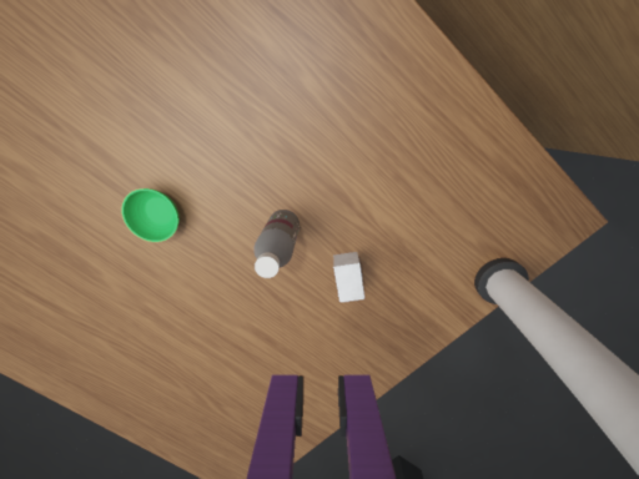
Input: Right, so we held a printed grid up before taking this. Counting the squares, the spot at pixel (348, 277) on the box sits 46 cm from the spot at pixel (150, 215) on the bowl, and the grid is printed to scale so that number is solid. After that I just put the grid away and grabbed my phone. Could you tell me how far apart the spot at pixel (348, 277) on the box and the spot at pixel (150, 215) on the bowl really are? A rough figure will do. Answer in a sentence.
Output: It comes to 46 cm.
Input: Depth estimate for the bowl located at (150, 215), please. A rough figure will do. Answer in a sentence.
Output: It's 69 cm away.
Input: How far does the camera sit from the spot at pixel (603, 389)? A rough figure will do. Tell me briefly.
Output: Depth: 39 cm.
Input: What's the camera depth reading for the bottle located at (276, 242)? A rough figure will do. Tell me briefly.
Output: 53 cm.
